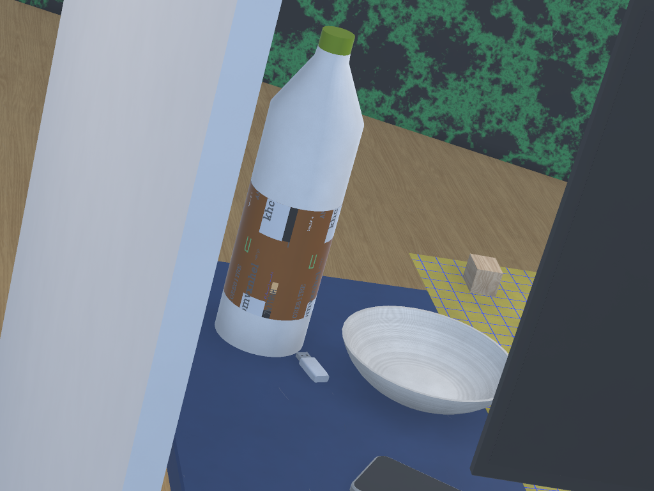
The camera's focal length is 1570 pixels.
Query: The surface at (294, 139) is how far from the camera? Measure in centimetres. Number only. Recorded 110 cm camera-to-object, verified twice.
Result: 110
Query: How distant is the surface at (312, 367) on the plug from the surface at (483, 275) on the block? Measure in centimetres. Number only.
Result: 25.5
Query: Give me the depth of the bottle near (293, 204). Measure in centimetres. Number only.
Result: 111.8
